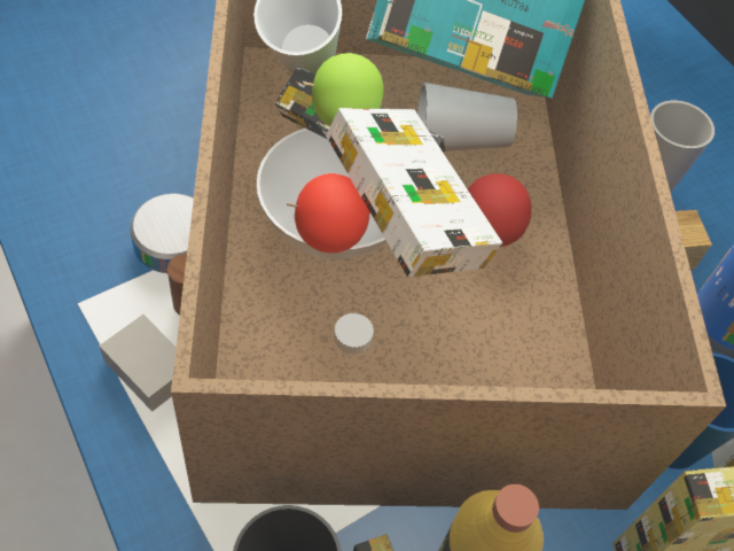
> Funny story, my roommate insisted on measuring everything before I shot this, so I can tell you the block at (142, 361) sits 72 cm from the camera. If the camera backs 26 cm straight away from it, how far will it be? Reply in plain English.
That would be 98 cm.
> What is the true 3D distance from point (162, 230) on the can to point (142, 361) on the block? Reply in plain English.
It comes to 13 cm.
